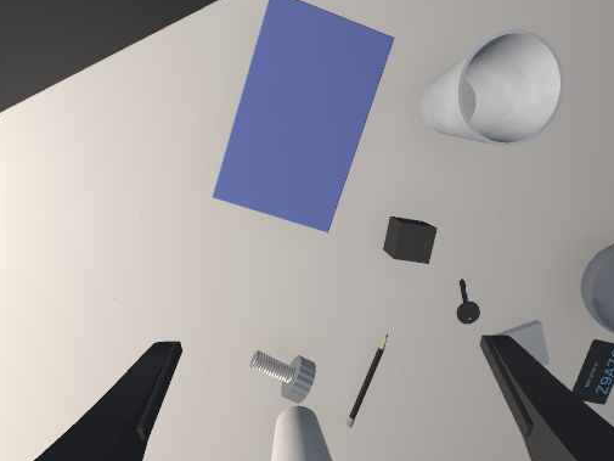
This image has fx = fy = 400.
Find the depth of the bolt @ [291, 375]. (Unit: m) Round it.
0.45 metres.
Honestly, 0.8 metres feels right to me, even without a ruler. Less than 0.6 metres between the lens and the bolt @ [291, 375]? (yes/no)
Yes.
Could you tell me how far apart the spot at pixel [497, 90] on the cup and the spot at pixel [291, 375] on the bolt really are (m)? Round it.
0.37 metres.
